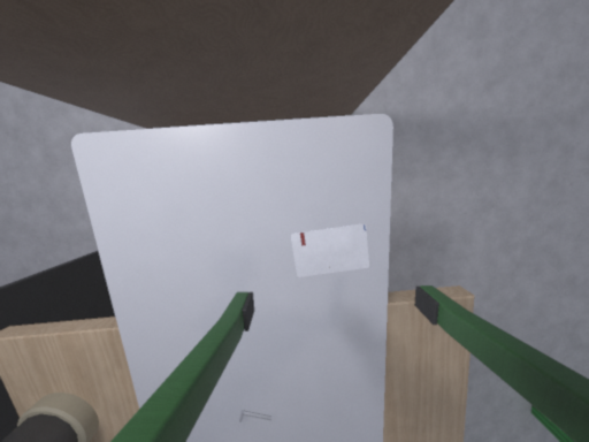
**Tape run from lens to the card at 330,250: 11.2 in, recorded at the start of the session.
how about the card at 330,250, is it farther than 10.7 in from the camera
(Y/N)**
Y

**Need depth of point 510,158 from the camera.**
36.5 in

